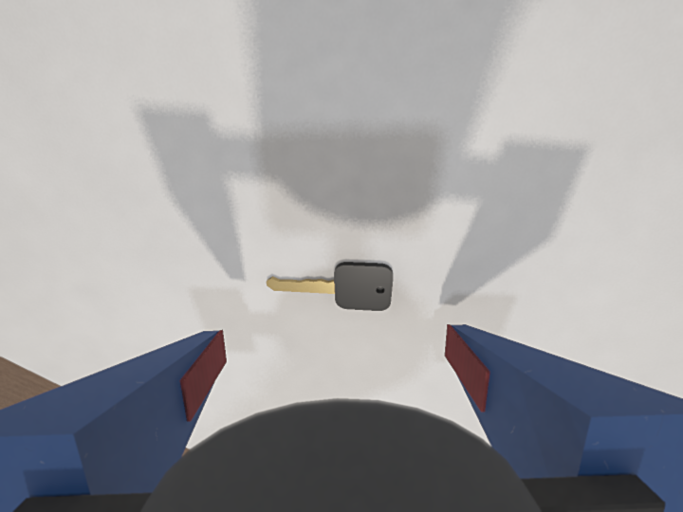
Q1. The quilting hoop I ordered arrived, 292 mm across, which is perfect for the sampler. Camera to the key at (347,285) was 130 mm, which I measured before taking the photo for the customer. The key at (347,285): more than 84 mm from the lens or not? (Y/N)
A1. Y

